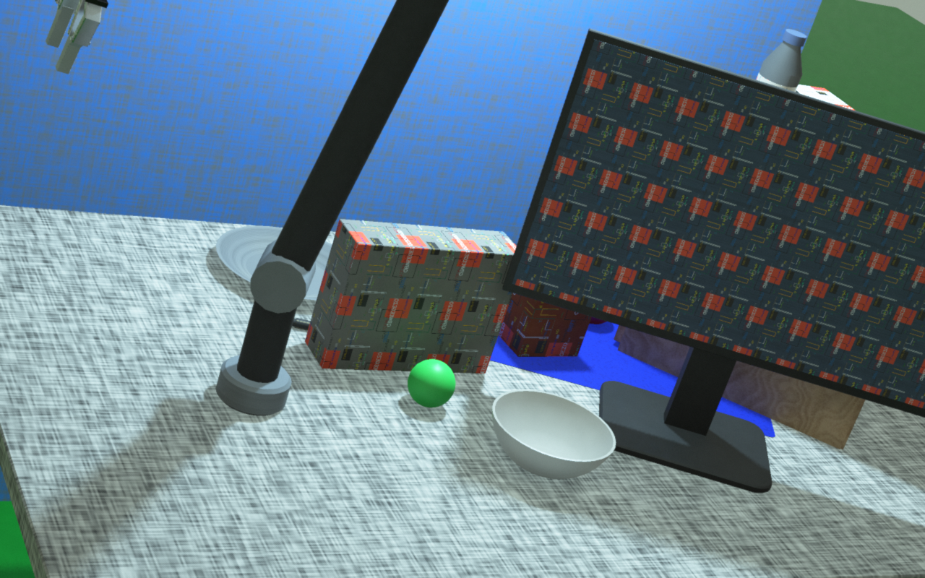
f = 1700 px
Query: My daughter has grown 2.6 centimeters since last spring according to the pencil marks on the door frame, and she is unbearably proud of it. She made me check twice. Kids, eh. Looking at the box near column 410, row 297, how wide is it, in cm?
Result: 23 cm.
